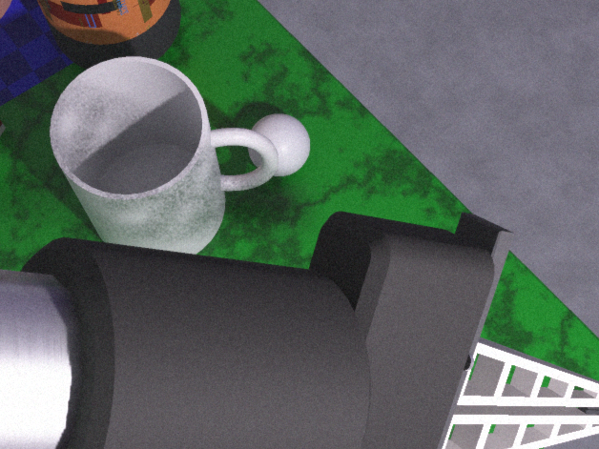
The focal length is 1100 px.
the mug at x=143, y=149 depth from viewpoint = 0.724 metres
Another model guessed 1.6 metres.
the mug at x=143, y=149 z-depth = 0.724 metres
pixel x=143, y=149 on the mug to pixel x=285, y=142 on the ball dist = 0.1 metres
